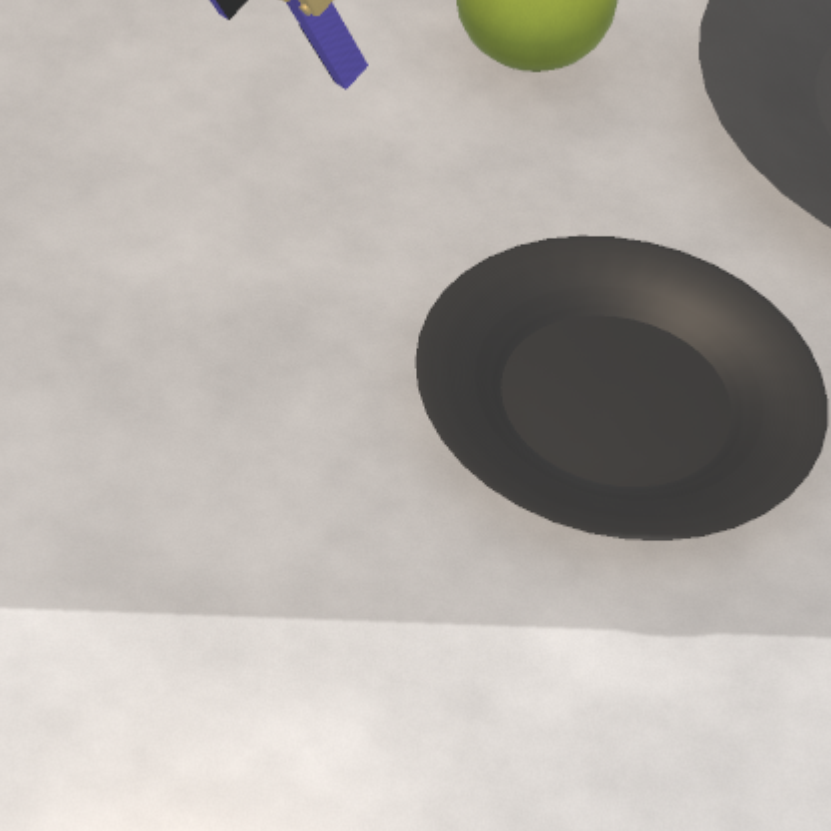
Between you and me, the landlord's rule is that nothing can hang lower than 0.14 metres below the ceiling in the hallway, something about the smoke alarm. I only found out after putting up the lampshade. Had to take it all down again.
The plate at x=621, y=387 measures 0.162 metres across.
